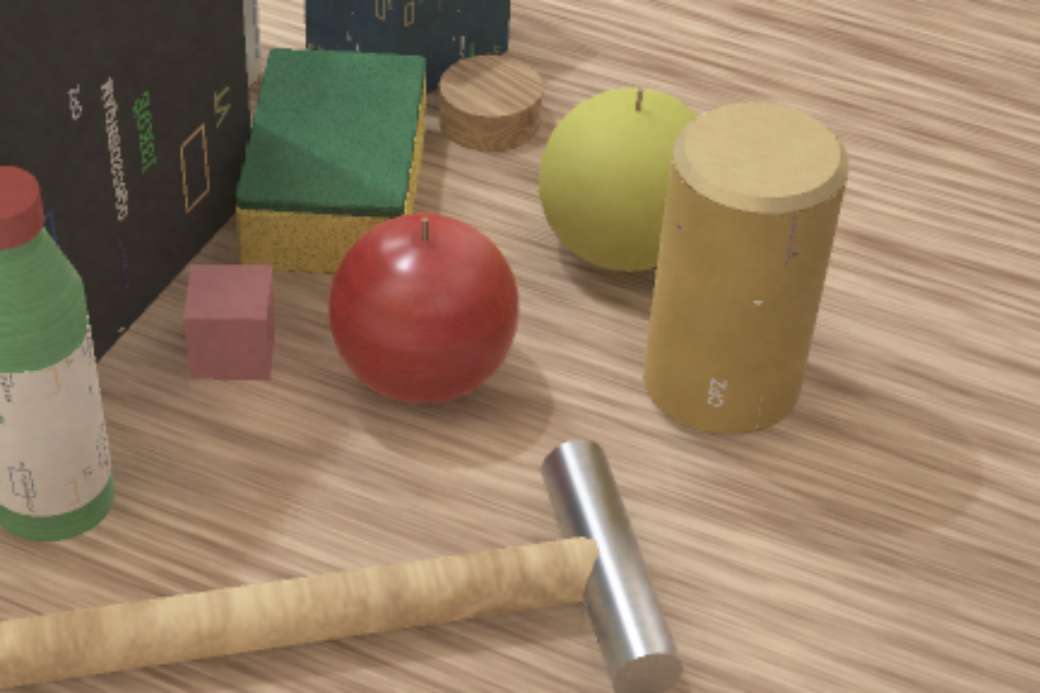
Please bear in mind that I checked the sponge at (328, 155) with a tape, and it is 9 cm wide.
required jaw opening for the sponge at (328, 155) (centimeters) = 9
